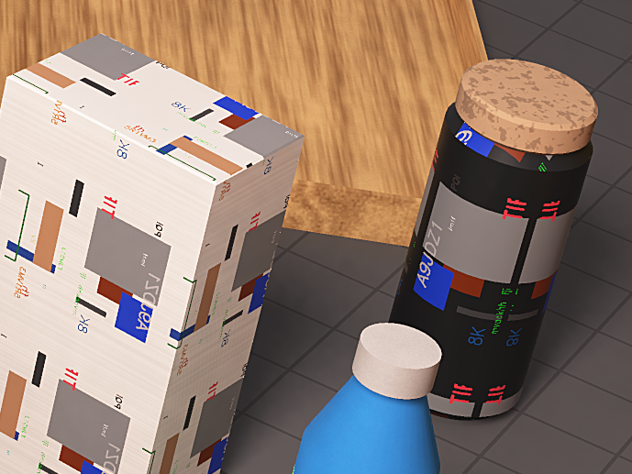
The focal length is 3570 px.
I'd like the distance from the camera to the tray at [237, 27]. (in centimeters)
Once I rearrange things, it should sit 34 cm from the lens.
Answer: 182 cm
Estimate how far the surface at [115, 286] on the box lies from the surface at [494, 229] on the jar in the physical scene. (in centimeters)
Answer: 20 cm
